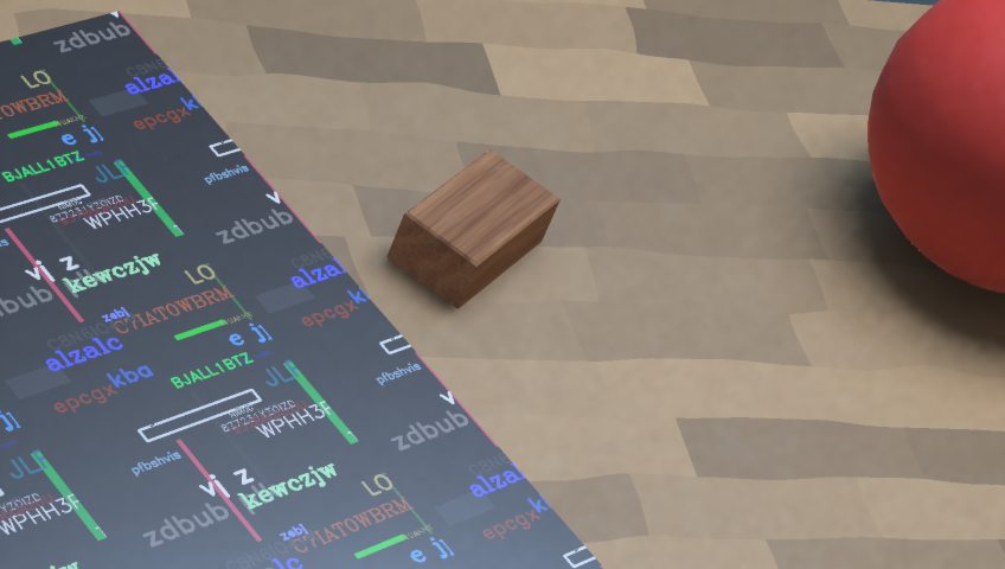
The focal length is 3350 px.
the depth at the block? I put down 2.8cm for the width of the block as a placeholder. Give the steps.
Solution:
Real size ≈ 2.5 cm
Edge pixels: (439, 186), (506, 269)
Size in the image = √((506 − 439)² + (269 − 186)²) = 107 px
Depth = focal length × real size ÷ size in the image = 3350 × 2.5 ÷ 107 = 78.3 cm
